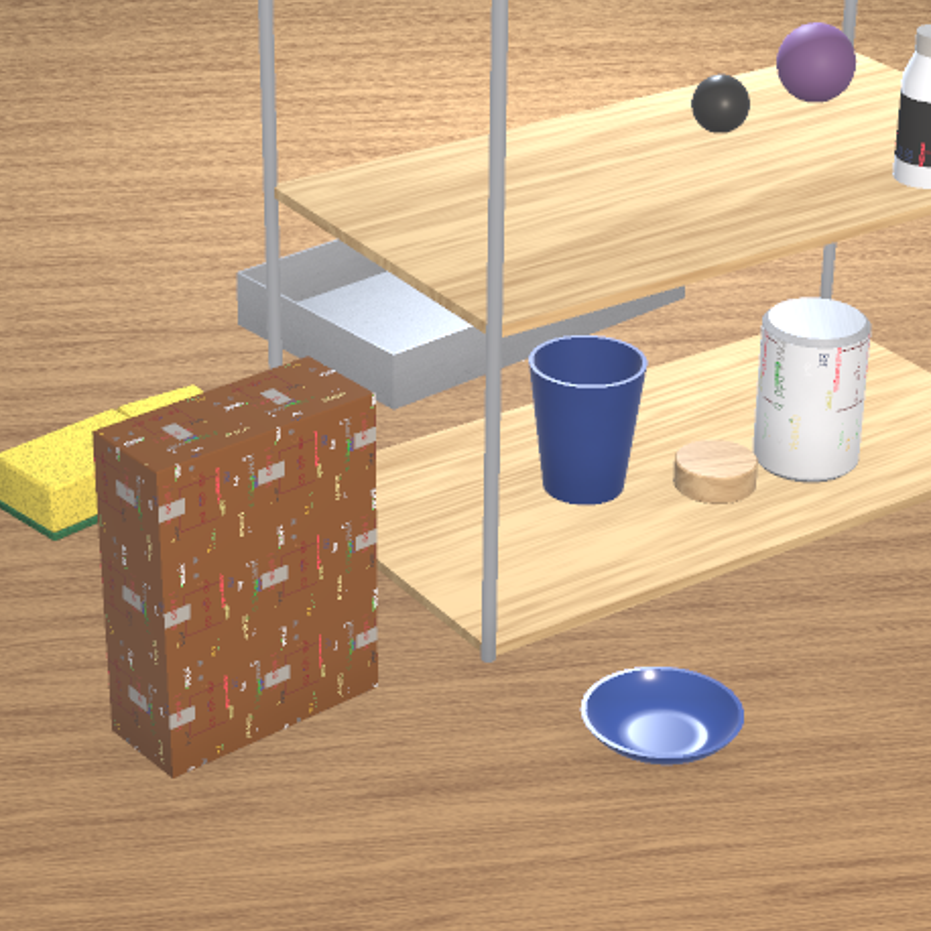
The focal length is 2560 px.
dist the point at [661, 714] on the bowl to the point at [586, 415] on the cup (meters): 0.25
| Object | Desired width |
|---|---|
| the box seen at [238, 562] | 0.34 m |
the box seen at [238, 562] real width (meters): 0.16
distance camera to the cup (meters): 1.7
